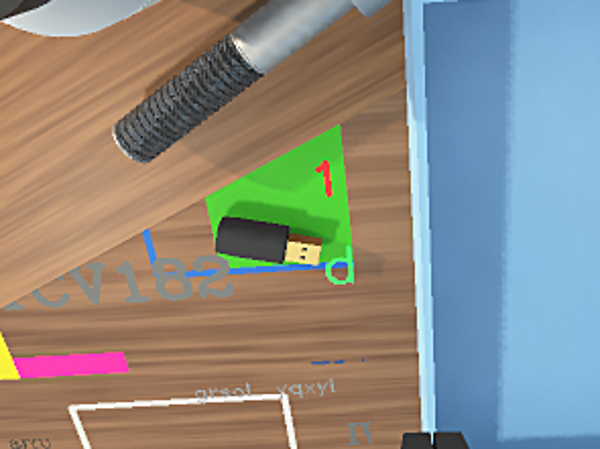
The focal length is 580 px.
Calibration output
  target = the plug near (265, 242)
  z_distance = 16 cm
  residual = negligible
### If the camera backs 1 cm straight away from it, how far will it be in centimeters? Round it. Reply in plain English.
It works out to 17 cm.

